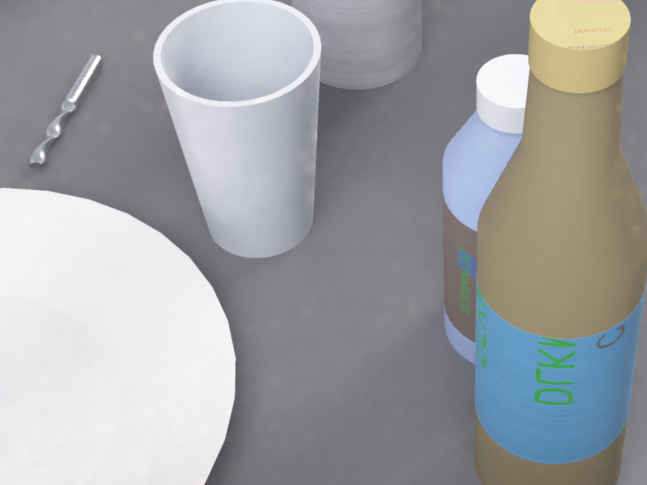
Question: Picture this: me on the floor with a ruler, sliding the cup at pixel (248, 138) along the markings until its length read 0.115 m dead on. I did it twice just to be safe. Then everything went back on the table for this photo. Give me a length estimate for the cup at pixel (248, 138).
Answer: 0.115 m

